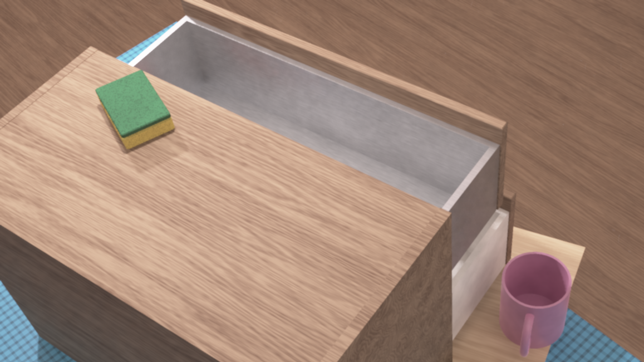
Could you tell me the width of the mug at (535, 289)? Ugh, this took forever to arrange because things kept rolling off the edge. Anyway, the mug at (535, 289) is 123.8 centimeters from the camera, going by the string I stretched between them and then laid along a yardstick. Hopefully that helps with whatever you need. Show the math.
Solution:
Distance from the camera: about 123.8 cm (as stated)
Endpoints: (500, 302), (567, 307)
Apparent size = sqrt((567 - 500)^2 + (307 - 302)^2) = 67 px
Focal length: about 880 px
Real size = distance from the camera * apparent size / focal length = 123.8 * 67 / 880 = 9.4 cm
